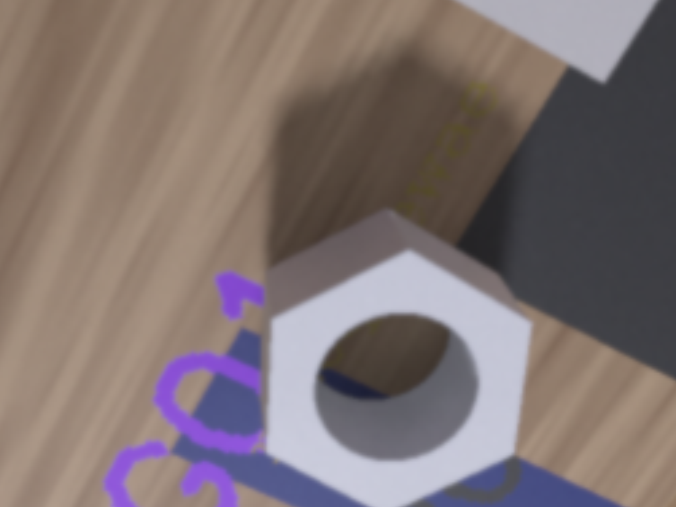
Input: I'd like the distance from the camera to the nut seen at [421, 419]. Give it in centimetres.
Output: About 15 centimetres.
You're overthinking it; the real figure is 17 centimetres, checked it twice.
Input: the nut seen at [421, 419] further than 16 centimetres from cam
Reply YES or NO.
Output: YES.
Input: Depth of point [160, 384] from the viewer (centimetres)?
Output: About 17 centimetres.
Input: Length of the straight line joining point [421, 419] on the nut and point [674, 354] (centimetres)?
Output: About 4 centimetres.
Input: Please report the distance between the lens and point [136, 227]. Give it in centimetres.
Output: About 16 centimetres.
